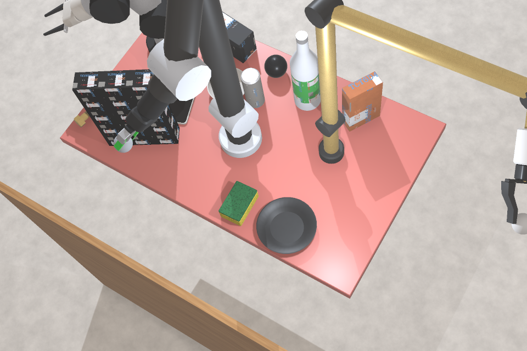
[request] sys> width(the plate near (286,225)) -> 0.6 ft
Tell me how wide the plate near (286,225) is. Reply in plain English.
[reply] No need to estimate: it's 0.6 ft.
